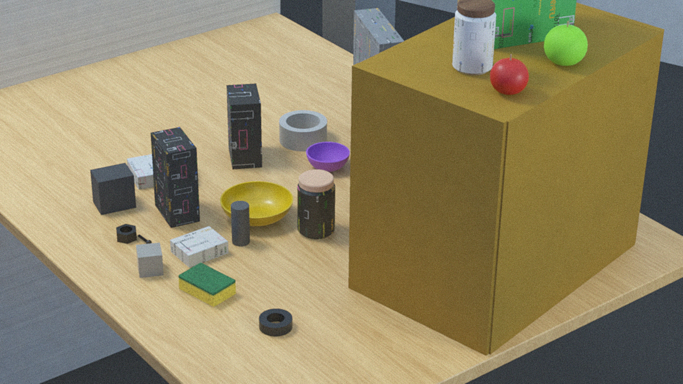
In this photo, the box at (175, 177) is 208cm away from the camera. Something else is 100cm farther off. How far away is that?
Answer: That would be 308cm.
